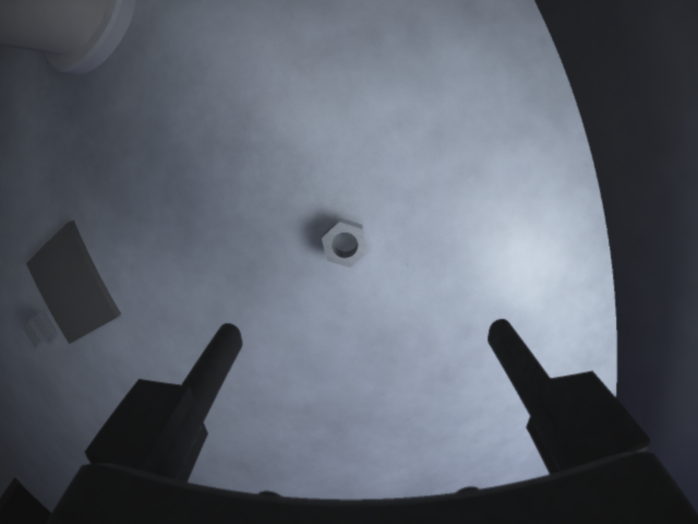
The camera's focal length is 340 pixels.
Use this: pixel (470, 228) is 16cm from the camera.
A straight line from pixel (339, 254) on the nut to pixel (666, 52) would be 21cm long.
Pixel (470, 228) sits 16cm from the camera.
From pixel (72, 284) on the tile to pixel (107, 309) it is 3cm.
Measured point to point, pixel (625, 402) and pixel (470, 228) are 33cm apart.
